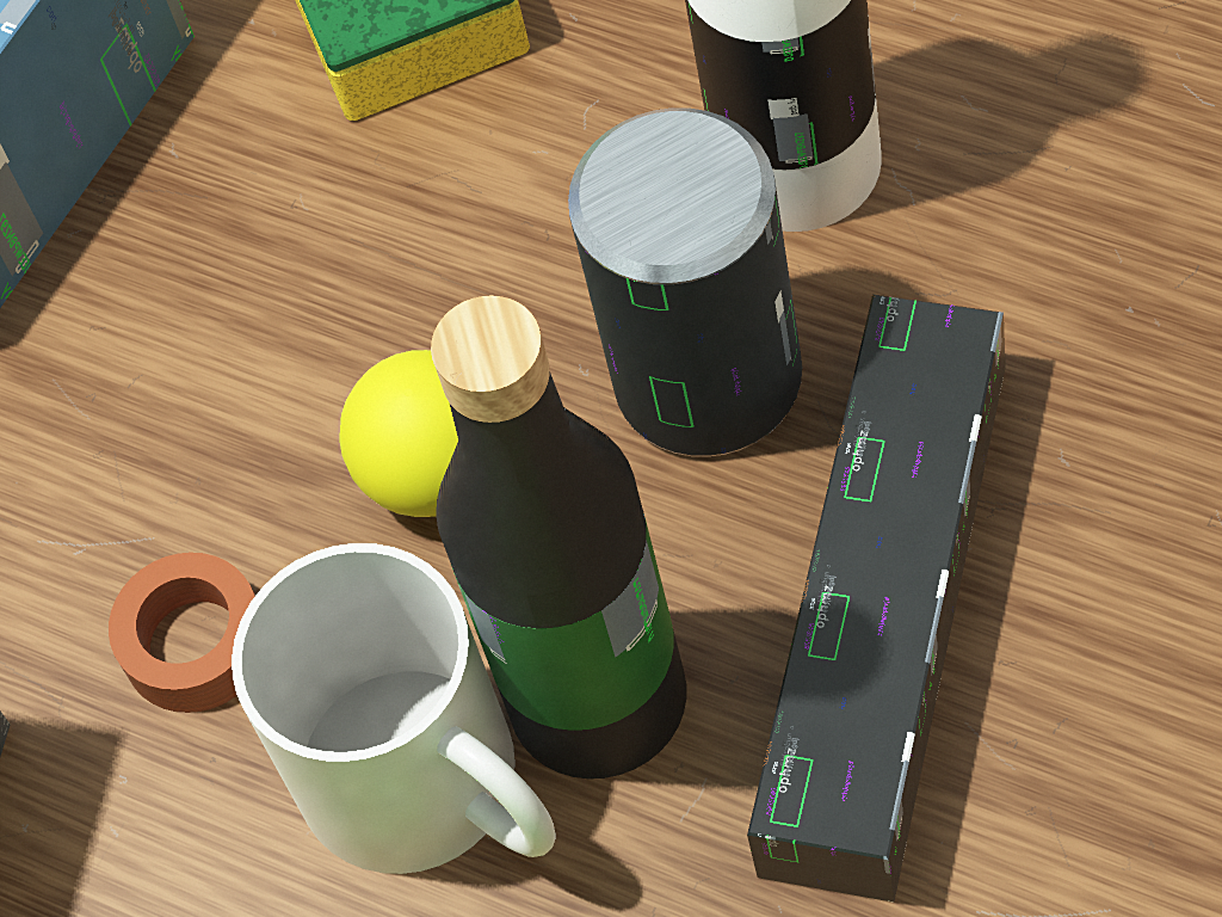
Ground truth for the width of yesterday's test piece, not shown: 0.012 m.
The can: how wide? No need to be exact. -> approx. 0.06 m
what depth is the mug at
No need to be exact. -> approx. 1.08 m
